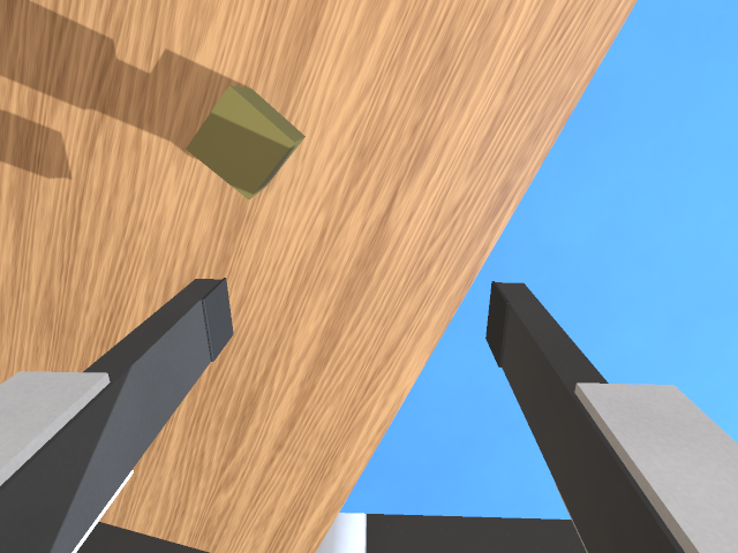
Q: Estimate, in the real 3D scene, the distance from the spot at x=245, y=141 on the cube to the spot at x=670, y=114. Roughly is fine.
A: Estimated: 22 centimeters.
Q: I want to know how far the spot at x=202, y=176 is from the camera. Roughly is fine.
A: Around 23 centimeters.
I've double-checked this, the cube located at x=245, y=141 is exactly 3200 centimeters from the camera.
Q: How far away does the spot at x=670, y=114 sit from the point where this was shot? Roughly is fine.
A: About 22 centimeters.
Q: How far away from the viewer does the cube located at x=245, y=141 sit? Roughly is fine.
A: I think there's been a mix-up: it looks like 19 centimeters, not 3200 centimeters.
